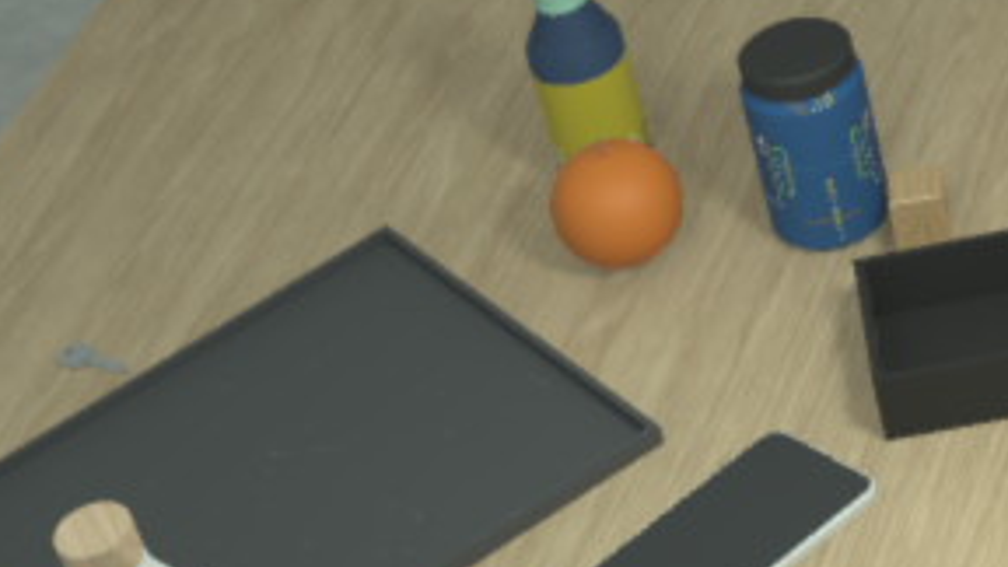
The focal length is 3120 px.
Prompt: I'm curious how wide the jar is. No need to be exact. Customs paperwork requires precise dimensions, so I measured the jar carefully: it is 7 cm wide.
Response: 7 cm wide.

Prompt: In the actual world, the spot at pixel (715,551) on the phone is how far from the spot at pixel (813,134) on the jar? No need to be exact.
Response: Straight line: 27 cm.

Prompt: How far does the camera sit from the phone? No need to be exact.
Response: That's 168 cm.

